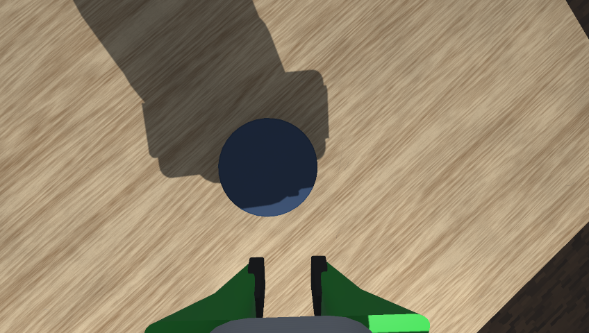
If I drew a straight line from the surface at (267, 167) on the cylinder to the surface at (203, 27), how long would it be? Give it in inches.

3.6

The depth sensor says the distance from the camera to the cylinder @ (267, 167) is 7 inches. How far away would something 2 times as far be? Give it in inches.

14

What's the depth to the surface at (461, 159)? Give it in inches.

8.7

